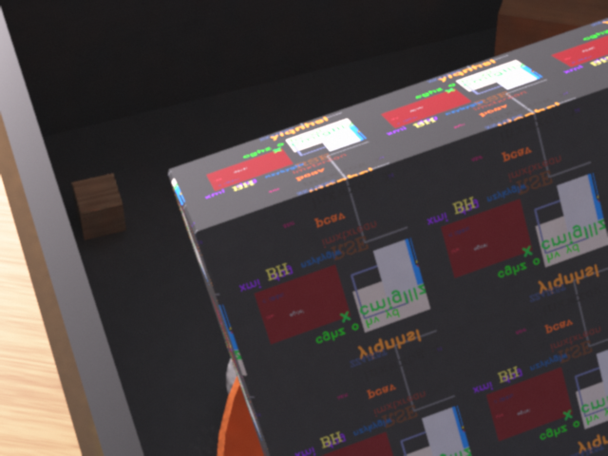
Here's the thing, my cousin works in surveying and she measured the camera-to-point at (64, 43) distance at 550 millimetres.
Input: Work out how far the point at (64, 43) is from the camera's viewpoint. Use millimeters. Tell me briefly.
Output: 550 millimetres, as you mentioned.
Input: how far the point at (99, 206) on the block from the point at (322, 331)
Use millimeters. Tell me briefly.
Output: It comes to 245 millimetres.
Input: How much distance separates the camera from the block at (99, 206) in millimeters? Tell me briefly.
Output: That's 541 millimetres.
